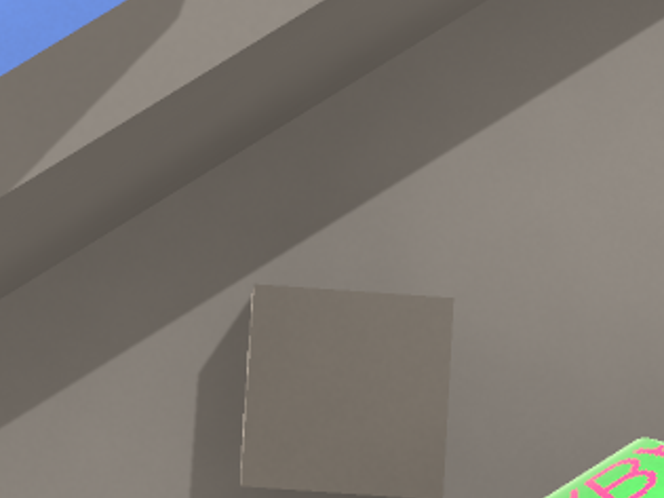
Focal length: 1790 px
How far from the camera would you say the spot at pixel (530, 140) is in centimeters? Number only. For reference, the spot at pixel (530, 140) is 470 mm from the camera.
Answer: 47
